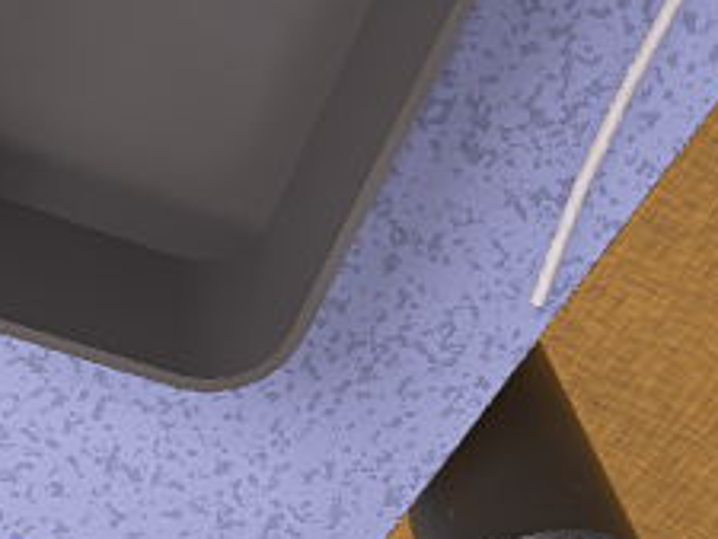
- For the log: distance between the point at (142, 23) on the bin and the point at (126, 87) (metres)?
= 0.021
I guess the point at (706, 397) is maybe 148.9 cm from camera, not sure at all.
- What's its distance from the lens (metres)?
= 1.512
